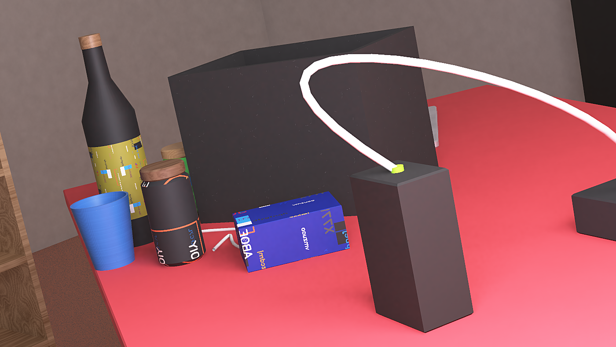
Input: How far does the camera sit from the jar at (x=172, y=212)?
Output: 141.1 cm
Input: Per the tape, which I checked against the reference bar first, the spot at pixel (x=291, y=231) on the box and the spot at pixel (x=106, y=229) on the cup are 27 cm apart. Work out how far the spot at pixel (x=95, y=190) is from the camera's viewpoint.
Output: 201 cm
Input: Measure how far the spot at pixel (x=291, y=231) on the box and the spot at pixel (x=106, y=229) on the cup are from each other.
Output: 27 cm
